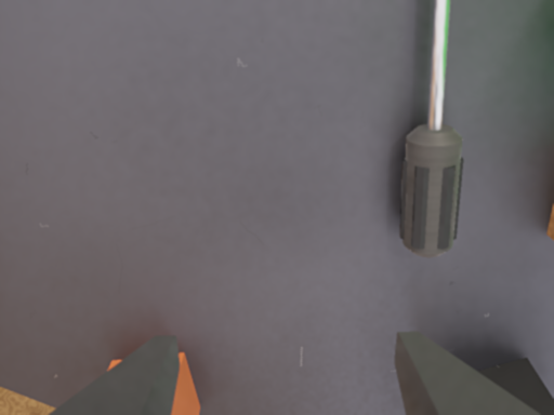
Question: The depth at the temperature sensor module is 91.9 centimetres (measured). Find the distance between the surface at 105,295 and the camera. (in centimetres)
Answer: I'd say 19 centimetres.

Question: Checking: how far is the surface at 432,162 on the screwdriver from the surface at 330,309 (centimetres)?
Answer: The distance is about 7.4 centimetres.

